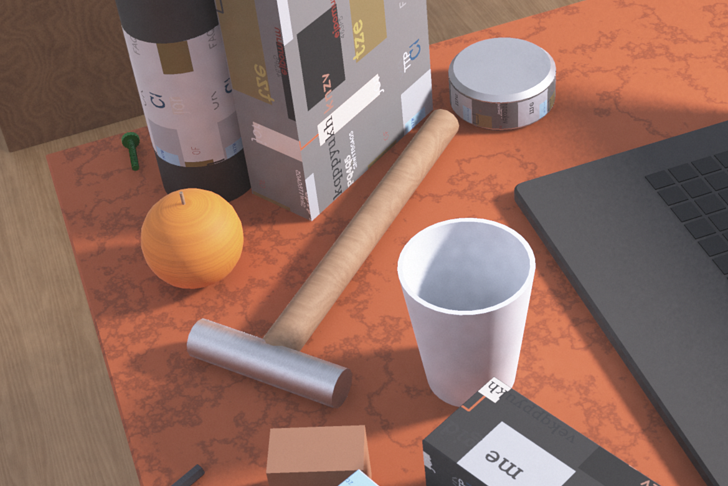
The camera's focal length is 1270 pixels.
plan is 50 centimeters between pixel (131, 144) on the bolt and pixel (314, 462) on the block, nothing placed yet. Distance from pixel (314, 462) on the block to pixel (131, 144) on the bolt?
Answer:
38.6 centimeters
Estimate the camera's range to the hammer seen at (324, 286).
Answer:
86.1 centimeters
